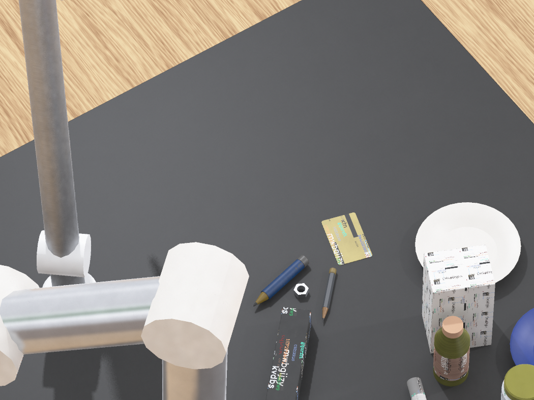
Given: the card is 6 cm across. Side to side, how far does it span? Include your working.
Real size ≈ 6.0 cm (as stated)
Answer: 6.0 cm
